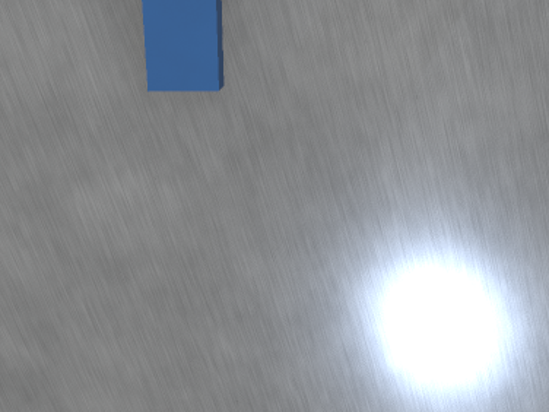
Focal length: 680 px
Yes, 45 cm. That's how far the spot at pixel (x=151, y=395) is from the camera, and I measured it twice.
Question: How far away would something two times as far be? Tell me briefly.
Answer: Going by the figure you gave, it's 90 cm.

